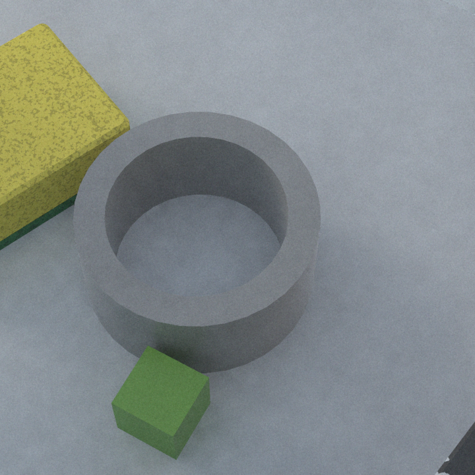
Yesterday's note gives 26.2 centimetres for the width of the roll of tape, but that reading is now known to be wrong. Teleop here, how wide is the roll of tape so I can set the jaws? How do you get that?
Depth ≈ 48.3 cm
Endpoints: (73, 226), (316, 256)
Apparent size = √((316 − 73)² + (256 − 226)²) = 245 px
Focal length ≈ 1190 px
True size = depth × apparent size / focal length = 48.3 × 245 / 1190 = 9.9 cm
